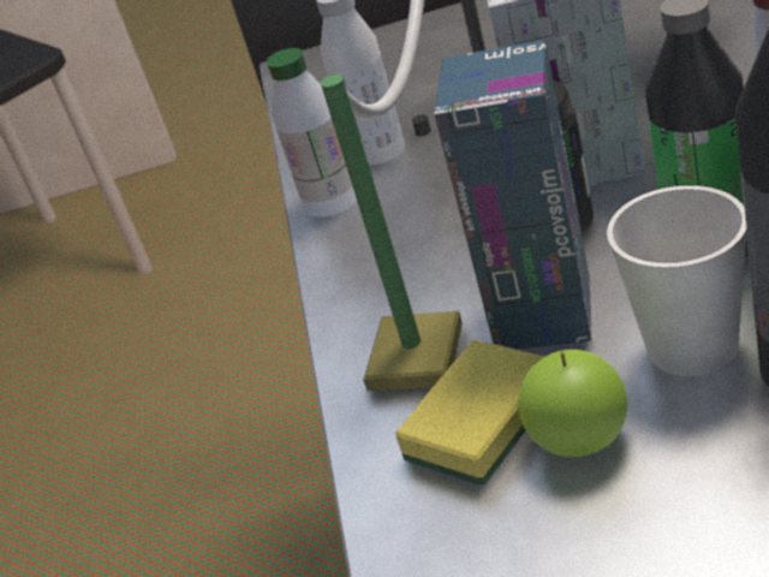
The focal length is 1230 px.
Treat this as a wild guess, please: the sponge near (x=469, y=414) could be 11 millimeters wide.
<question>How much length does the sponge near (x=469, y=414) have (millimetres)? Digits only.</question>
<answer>99</answer>
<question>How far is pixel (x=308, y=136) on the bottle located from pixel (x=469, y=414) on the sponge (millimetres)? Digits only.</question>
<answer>329</answer>
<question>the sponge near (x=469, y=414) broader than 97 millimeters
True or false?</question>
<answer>False</answer>
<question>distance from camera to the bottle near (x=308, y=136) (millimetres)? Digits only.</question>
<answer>1005</answer>
